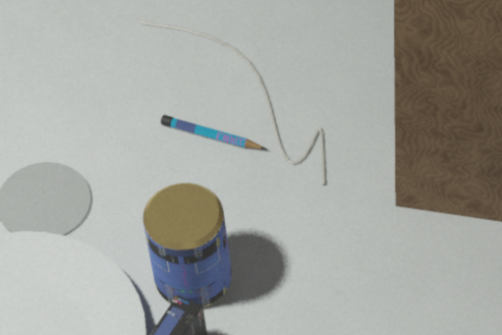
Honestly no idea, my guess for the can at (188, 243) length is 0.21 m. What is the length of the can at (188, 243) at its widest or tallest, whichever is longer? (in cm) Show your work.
Distance from the camera ≈ 193.8 cm
Opposite edges: (179, 183), (194, 301)
Size in the image = √((194 − 179)² + (301 − 183)²) = 119 px
Focal length ≈ 2090 px
Actual size = distance from the camera × size in the image ÷ focal length = 193.8 × 119 ÷ 2090 = 11.0 cm
